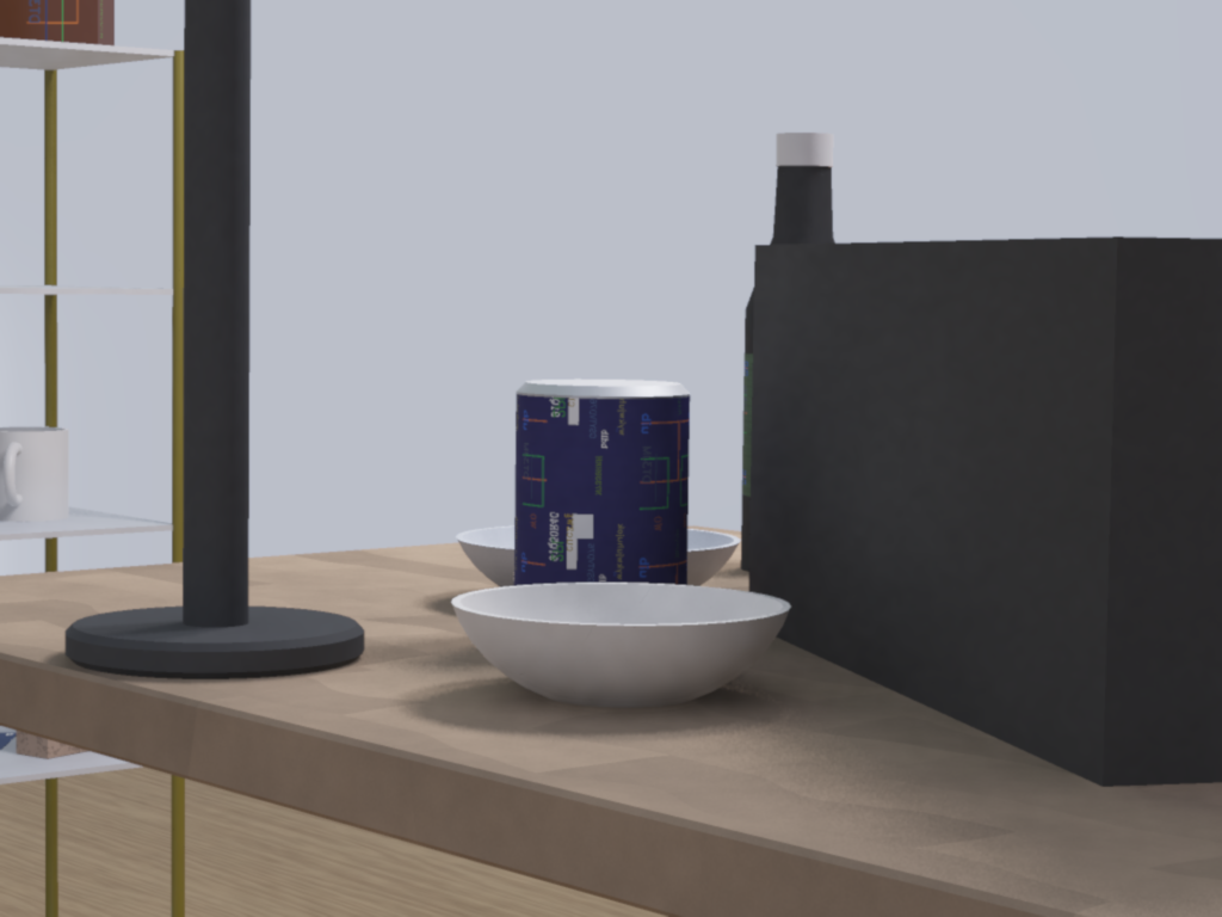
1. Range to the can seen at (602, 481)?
1.089m.
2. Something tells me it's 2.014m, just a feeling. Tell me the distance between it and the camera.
1.089m.
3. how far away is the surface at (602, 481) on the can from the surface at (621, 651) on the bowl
0.176m.
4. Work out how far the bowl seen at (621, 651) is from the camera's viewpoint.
0.922m.
